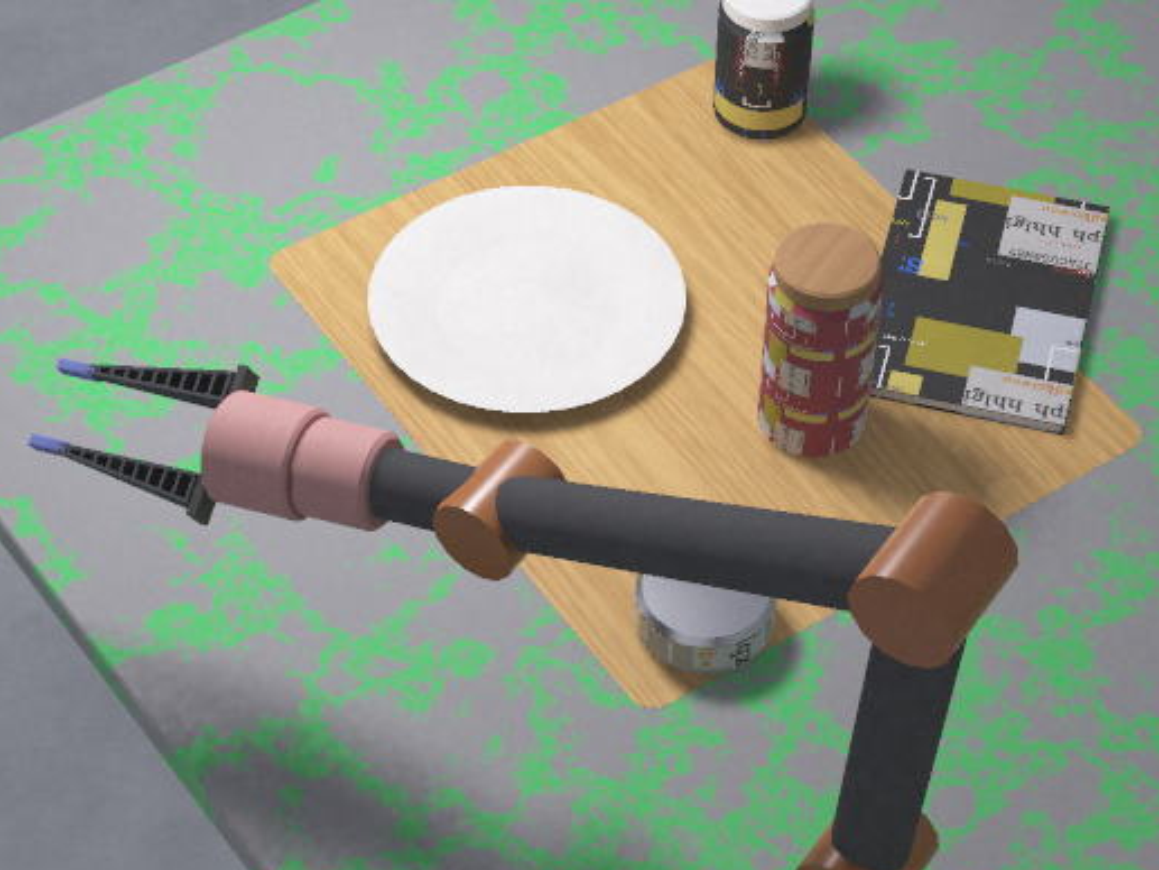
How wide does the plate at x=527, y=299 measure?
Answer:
about 0.21 metres
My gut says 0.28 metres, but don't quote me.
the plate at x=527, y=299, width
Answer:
about 0.21 metres
